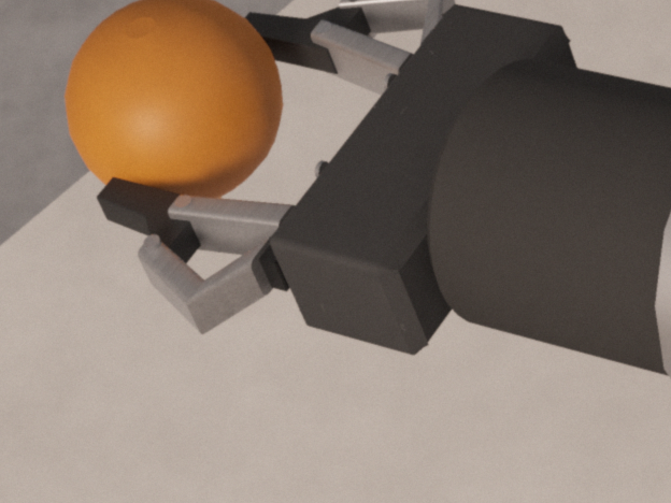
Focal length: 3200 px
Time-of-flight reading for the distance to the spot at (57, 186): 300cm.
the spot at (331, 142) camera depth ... 149.2cm
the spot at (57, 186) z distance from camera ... 300cm
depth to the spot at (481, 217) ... 92.6cm
